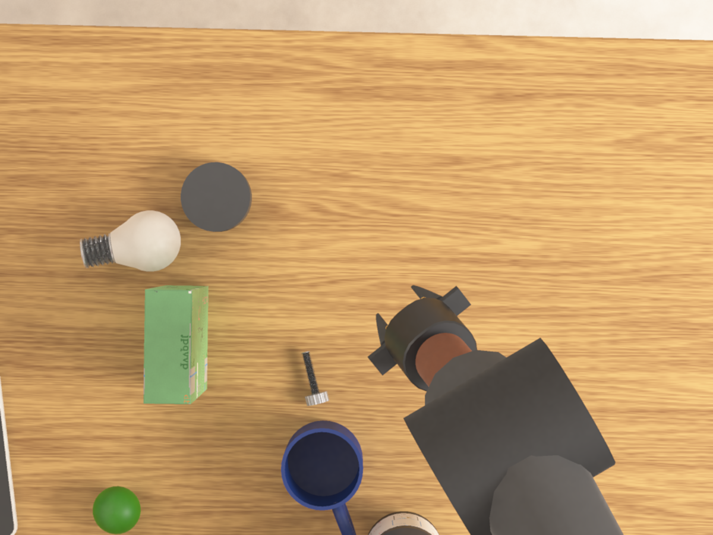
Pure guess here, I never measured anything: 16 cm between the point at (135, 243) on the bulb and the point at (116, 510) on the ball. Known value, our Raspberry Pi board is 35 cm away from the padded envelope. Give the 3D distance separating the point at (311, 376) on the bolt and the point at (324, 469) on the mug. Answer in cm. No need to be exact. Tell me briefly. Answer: roughly 8 cm
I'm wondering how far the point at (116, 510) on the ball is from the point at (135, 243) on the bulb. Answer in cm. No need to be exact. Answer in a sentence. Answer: The distance is about 22 cm.
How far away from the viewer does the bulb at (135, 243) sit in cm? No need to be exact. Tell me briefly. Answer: 169 cm from the camera.
